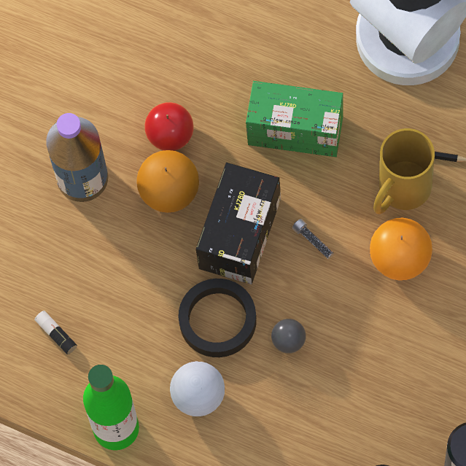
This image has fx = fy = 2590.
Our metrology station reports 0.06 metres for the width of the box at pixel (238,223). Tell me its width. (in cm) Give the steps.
True size: about 6.0 cm, as given
There's nothing to calculate: the width is 6.0 cm.
